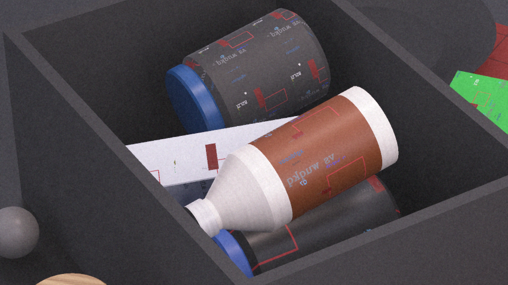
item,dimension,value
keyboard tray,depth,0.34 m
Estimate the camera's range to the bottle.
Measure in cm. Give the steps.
Actual size ≈ 16.3 cm
Edge pixels: (197, 222), (386, 117)
Apparent size = √((386 − 197)² + (222 − 117)²) = 216 px
Focal length ≈ 1880 px
Distance = focal length × actual size ÷ apparent size = 1880 × 16.3 ÷ 216 = 141.9 cm
